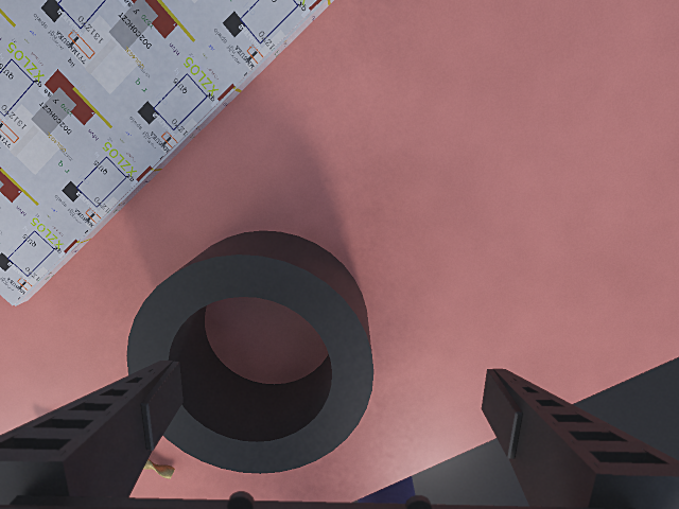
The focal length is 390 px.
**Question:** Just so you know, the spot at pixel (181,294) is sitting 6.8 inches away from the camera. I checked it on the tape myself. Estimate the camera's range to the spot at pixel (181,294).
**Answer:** 6.8 inches

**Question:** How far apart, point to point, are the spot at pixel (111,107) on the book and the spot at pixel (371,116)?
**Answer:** 4.9 inches

